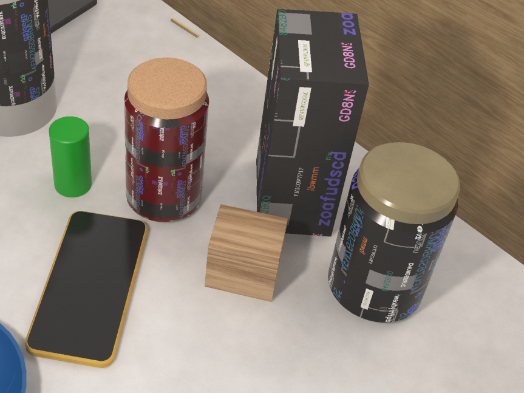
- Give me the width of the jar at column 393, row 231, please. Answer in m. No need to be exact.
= 0.08
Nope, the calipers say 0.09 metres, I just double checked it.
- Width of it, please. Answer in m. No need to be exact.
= 0.09
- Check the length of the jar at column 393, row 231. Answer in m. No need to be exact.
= 0.18
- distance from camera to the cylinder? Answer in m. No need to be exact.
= 0.86
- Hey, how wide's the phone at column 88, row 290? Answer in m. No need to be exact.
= 0.09
